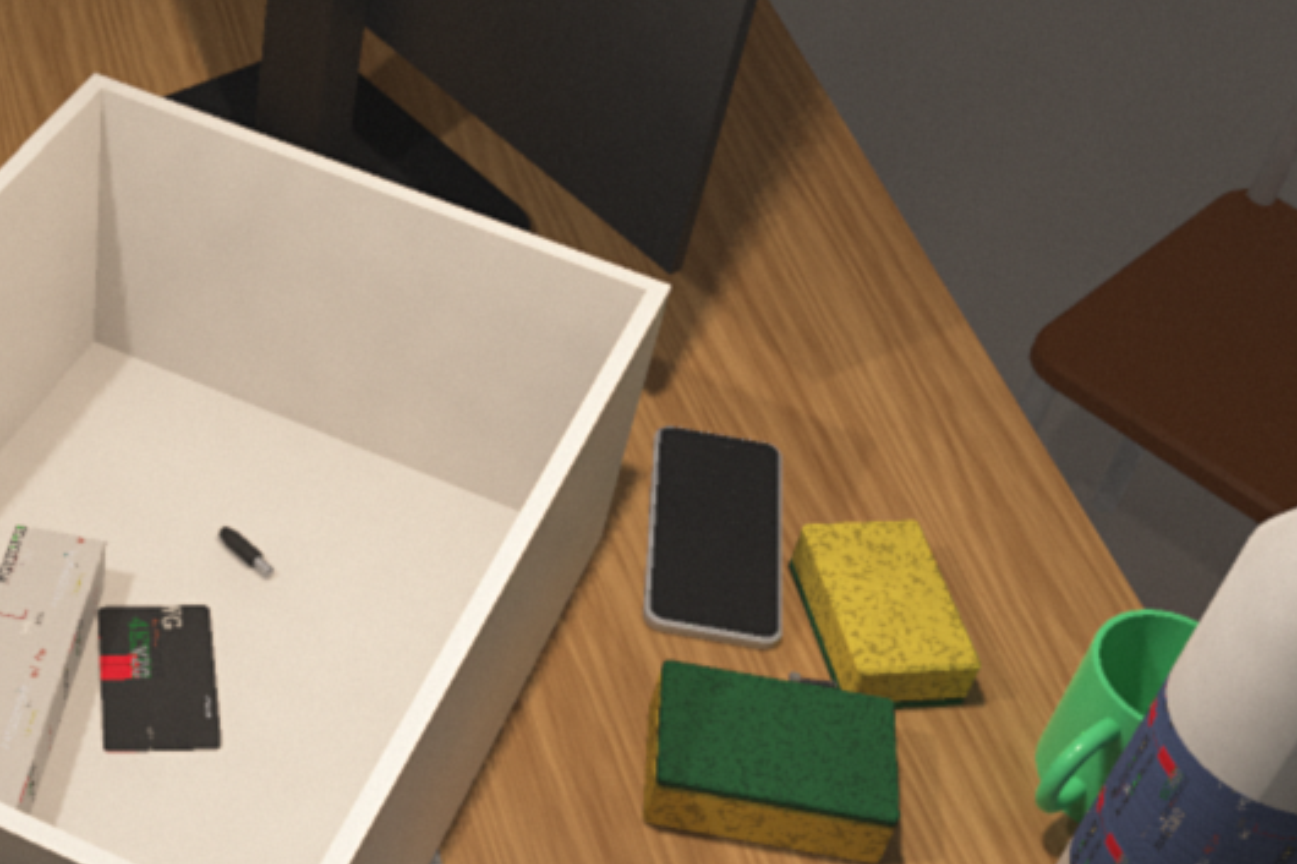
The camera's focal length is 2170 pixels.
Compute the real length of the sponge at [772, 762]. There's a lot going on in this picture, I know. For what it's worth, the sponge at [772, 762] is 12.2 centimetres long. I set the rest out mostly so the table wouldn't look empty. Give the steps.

Real size = 12.2 cm, as given
No estimate is needed, so the answer is 12.2 cm.
